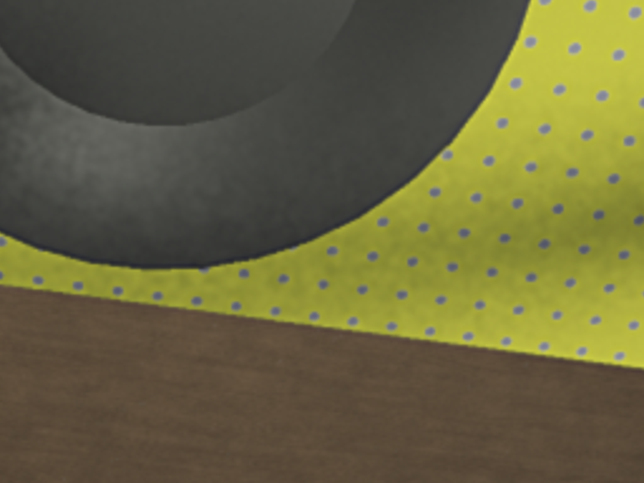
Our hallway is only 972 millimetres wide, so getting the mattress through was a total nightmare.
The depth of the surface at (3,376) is 1459 millimetres.
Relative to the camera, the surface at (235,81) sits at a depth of 369 millimetres.
